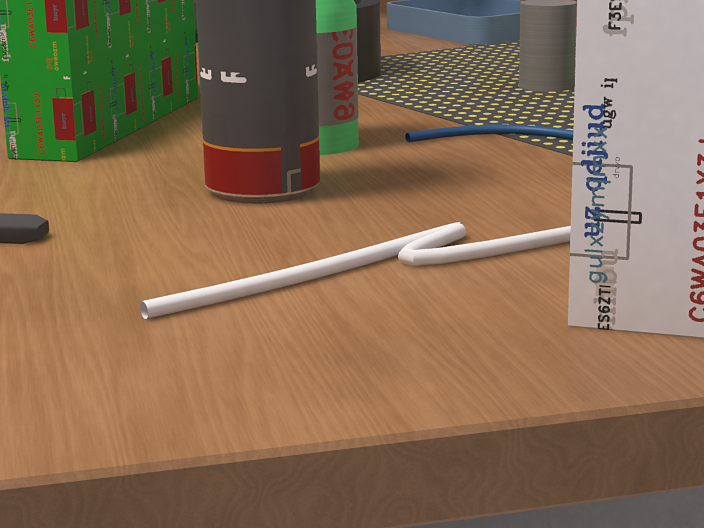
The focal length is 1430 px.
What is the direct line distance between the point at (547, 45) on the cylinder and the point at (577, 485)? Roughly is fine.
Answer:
20 in.
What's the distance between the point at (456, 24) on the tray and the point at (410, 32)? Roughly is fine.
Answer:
2 in.
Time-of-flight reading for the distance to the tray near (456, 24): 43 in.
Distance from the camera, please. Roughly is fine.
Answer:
43 in.
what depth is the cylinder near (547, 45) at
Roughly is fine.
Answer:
35 in.
